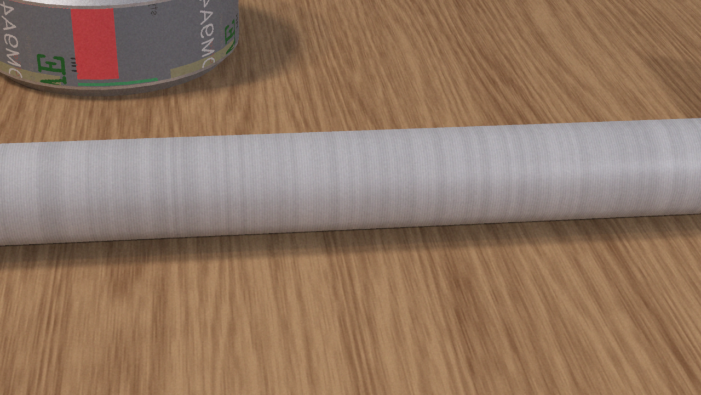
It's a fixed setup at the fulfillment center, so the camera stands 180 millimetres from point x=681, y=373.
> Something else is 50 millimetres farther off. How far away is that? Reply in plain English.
That would be 230 millimetres.
